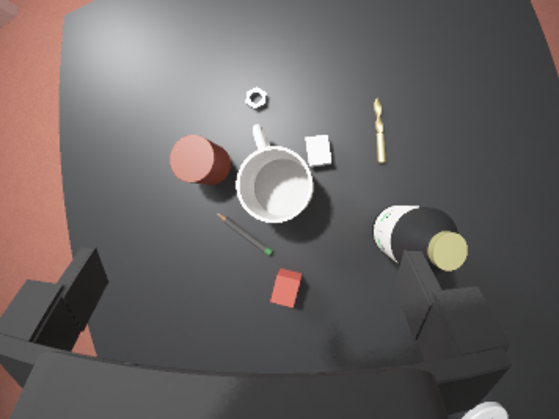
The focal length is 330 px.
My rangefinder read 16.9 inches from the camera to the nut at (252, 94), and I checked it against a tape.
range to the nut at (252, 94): 16.9 inches
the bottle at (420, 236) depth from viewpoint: 10.5 inches
